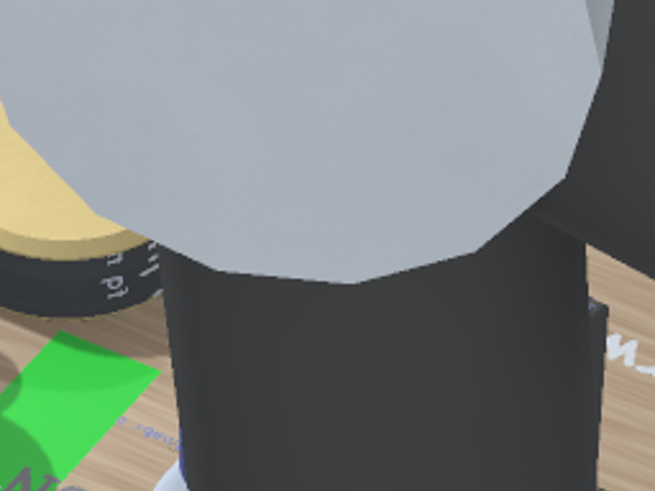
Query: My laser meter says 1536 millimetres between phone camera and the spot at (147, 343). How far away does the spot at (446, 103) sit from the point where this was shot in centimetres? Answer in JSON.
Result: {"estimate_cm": 81.6}
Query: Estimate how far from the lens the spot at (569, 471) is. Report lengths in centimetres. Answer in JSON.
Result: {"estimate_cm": 92.8}
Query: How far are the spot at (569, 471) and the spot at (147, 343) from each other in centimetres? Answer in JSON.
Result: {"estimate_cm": 61.7}
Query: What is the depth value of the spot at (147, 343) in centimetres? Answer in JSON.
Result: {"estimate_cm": 153.6}
